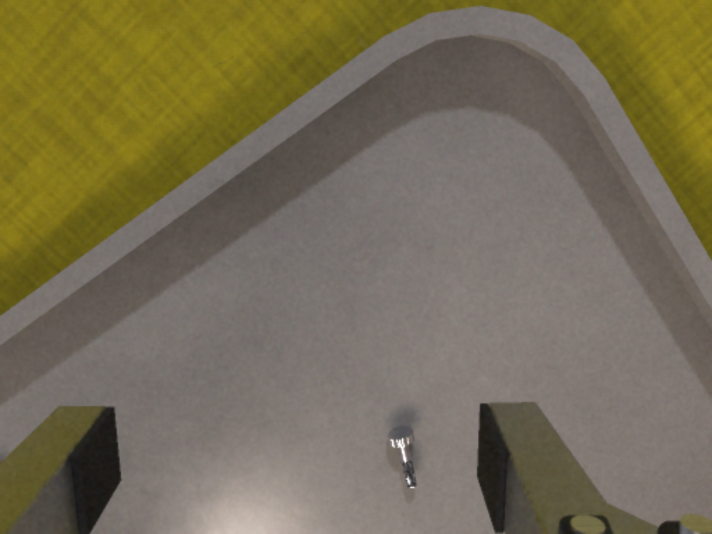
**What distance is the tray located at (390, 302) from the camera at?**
~25.3 cm

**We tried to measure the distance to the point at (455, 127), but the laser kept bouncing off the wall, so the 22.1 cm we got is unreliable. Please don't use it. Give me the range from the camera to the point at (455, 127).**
~23.7 cm

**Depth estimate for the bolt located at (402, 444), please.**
~25.8 cm

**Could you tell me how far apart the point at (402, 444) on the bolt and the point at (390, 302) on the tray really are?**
~5.1 cm

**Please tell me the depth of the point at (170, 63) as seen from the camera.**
~23.4 cm

